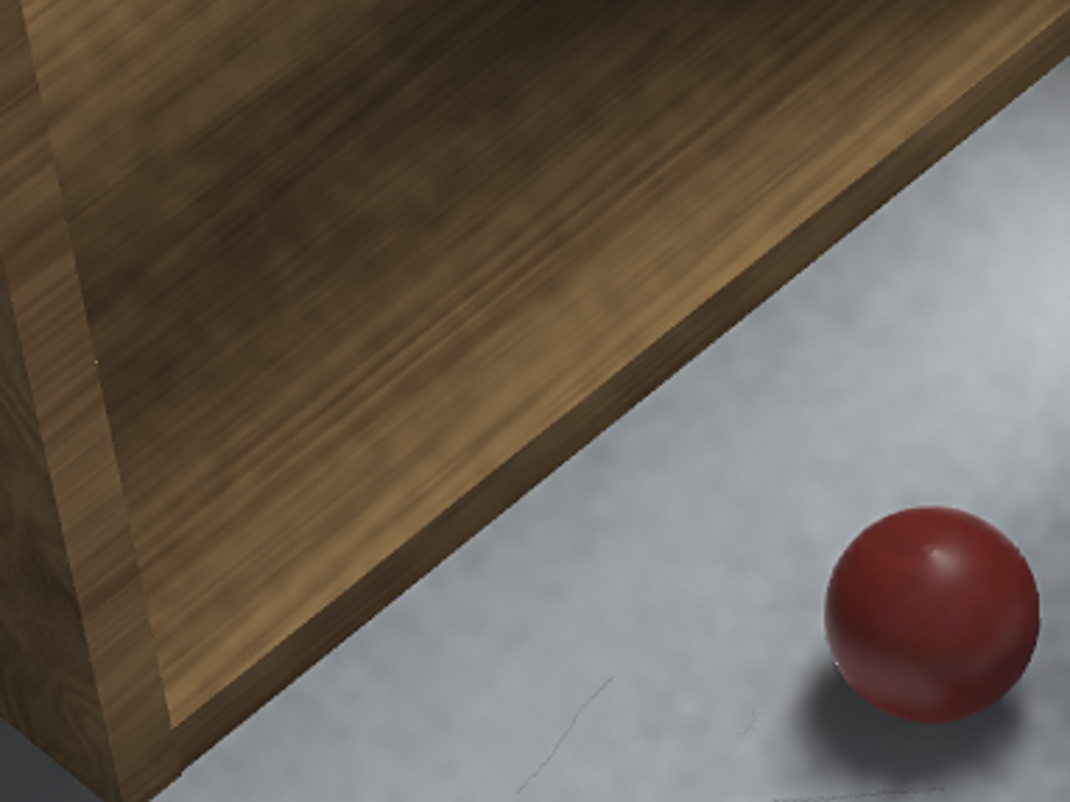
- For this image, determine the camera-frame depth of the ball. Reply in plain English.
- The z-distance from the camera to the ball is 116 cm.
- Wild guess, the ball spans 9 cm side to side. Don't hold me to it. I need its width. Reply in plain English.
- For the ball, the width is 4 cm.
